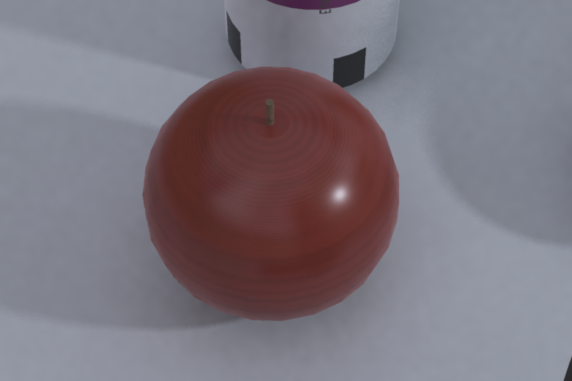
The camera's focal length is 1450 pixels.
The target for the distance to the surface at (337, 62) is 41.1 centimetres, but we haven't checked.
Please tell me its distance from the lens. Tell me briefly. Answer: 53.1 centimetres or so.
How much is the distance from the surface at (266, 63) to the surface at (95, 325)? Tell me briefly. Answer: I'd say 11.8 centimetres.
